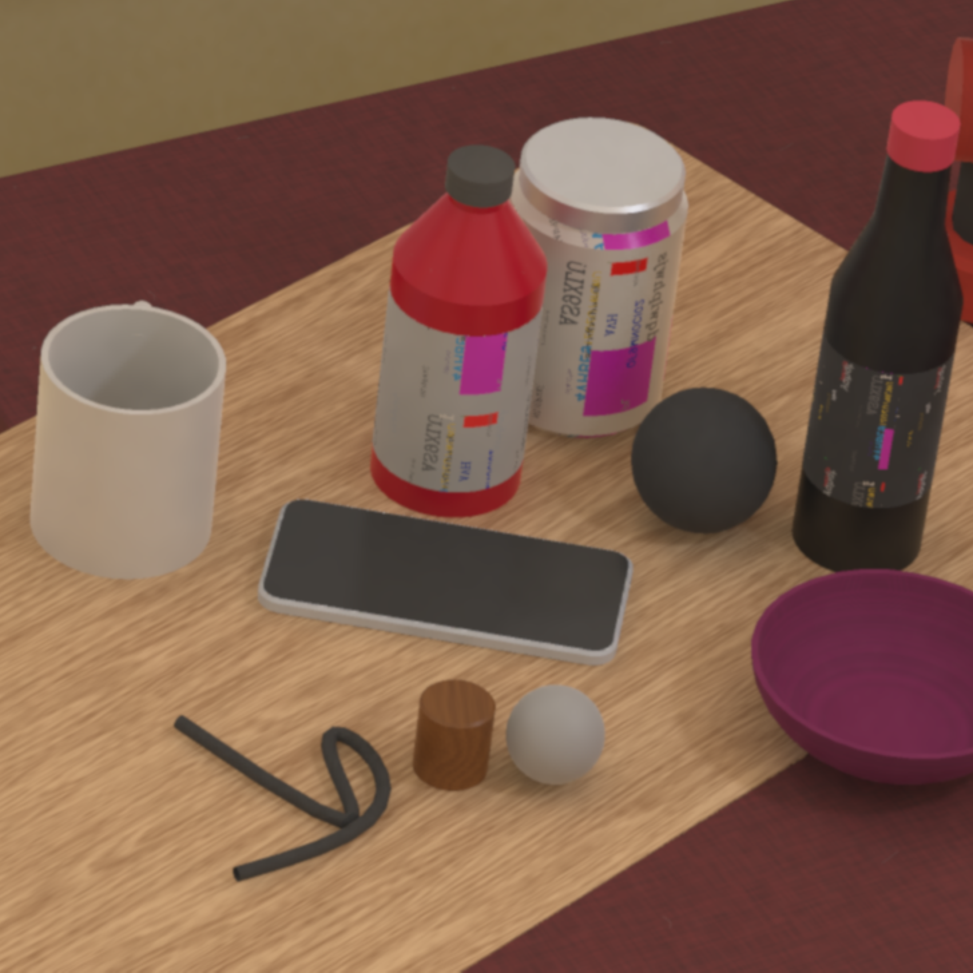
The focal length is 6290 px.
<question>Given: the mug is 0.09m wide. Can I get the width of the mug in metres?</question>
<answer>0.09</answer>
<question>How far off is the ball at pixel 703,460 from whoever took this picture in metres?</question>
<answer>3.19</answer>
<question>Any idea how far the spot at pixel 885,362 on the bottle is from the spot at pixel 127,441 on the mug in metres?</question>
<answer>0.38</answer>
